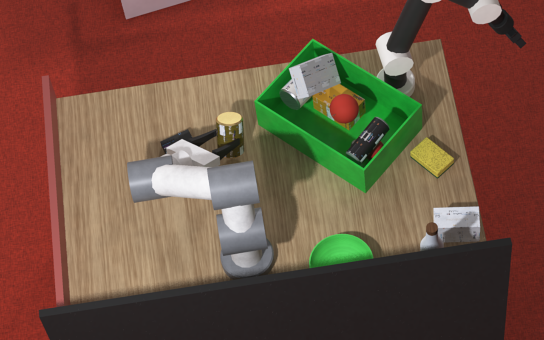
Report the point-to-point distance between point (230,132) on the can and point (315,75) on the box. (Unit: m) The distance from point (230,132) on the can to point (315,75) on the box is 0.28 m.
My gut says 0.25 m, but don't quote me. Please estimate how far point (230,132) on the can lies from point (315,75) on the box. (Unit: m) The Euclidean distance from point (230,132) on the can to point (315,75) on the box measures 0.28 m.
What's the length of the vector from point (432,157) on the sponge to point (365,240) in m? Straight-line distance, point (432,157) on the sponge to point (365,240): 0.3 m.
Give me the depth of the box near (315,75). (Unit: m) The distance between the lens and the box near (315,75) is 4.41 m.
